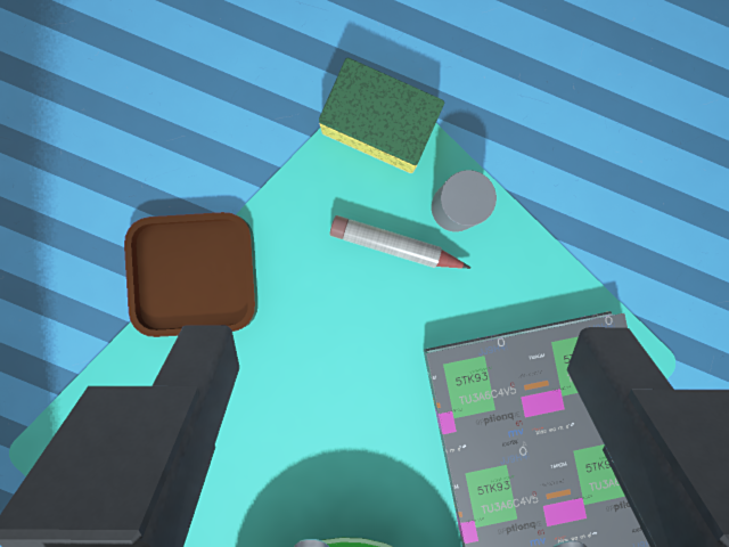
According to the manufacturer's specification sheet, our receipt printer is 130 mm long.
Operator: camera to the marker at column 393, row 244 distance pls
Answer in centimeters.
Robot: Roughly 36.4 centimetres
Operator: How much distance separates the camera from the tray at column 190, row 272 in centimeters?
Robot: Roughly 37.7 centimetres
